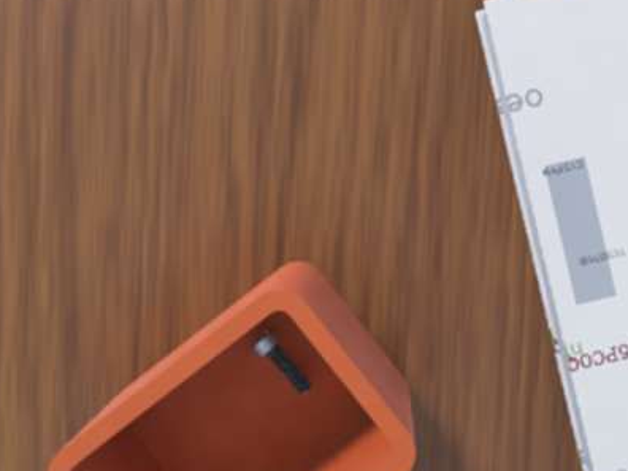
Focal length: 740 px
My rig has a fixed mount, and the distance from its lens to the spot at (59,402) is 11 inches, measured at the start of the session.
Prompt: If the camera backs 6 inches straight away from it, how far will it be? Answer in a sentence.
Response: That comes to 17 inches.

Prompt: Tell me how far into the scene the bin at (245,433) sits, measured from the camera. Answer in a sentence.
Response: The depth is 10.7 inches.

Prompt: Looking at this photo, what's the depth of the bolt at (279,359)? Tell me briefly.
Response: Depth: 10.2 inches.

